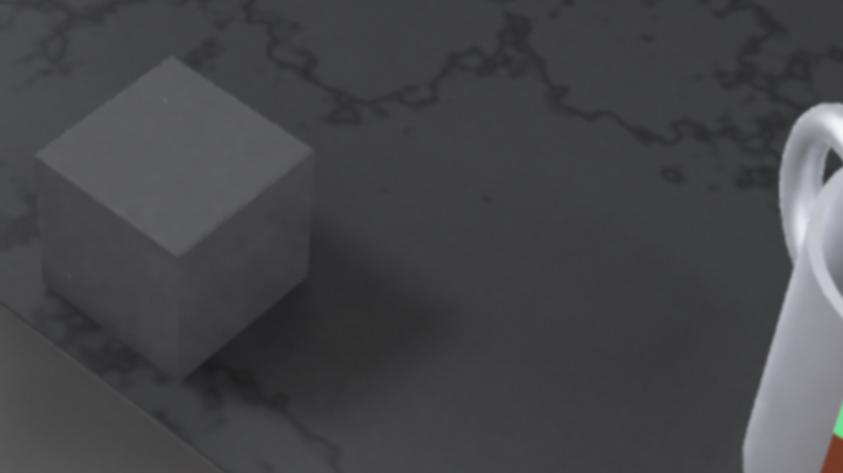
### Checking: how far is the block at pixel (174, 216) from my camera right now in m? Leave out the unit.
0.554

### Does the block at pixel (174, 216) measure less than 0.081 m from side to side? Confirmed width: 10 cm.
nope

